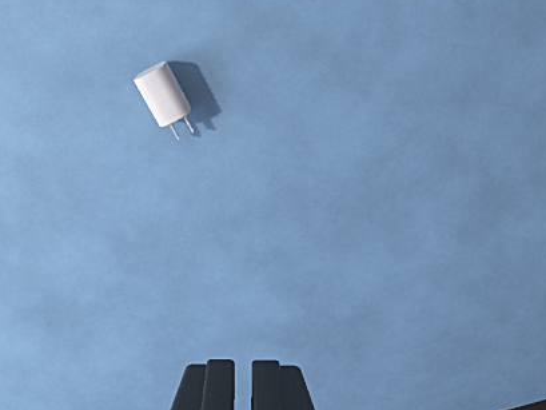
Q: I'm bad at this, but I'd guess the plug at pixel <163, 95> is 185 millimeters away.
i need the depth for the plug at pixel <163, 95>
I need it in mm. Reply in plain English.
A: The z-distance from the camera to the plug at pixel <163, 95> is 381 millimeters.
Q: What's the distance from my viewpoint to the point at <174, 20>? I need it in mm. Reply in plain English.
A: The camera is separated from the point at <174, 20> by 386 millimeters.
